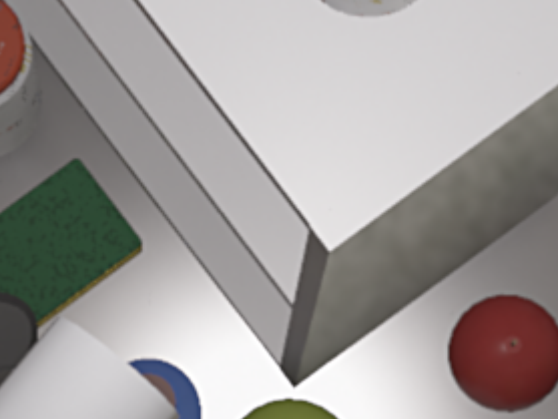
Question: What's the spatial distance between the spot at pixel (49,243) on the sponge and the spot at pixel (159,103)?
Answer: 0.21 m

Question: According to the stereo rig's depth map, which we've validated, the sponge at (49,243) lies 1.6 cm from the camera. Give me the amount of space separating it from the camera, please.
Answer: I think there's been a mix-up: it looks like 1.61 m, not 1.6 cm.

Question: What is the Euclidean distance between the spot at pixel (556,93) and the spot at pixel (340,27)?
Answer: 0.1 m

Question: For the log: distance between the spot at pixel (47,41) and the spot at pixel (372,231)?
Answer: 0.45 m

